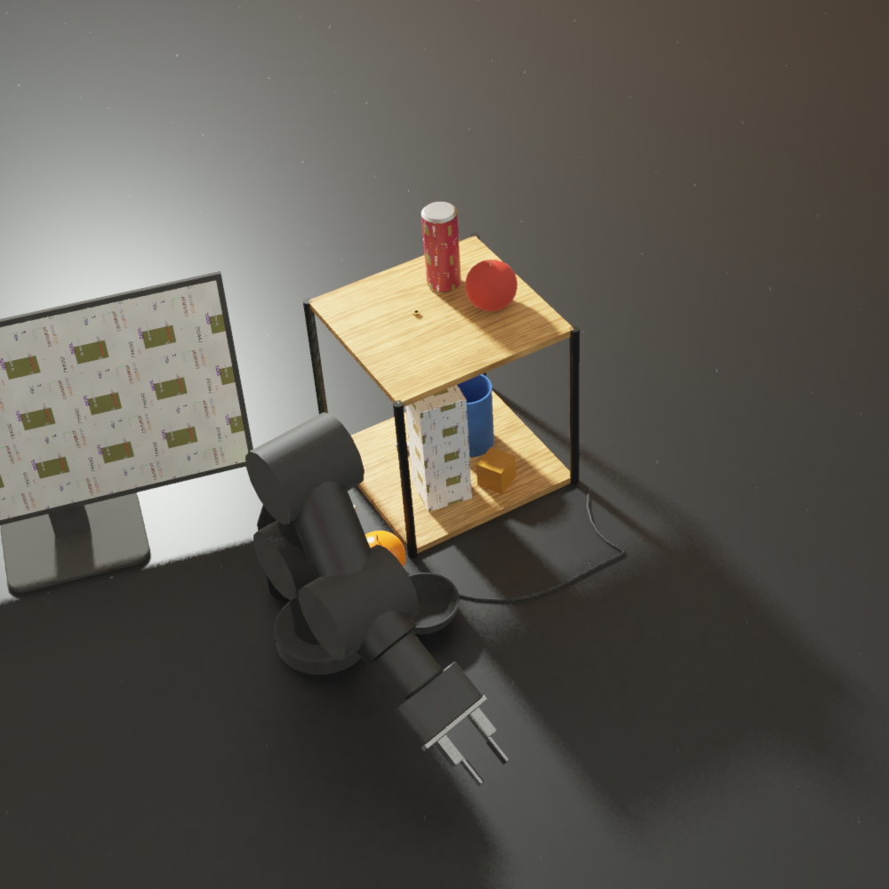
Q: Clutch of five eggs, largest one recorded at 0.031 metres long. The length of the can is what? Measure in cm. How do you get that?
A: Depth ~ 239.7 cm
Endpoints: (438, 202), (444, 291)
Size in the image = sqrt((444 - 438)**2 + (291 - 202)**2) = 89 px
Focal length ~ 1610 px
Real size = depth * size in the image / focal length = 239.7 * 89 / 1610 = 13.3 cm
